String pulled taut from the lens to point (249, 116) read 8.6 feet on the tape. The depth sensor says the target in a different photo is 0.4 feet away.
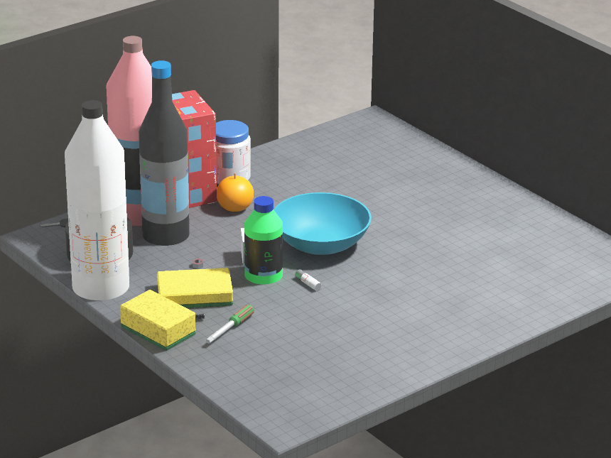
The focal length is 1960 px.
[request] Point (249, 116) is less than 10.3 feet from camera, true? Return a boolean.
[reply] true
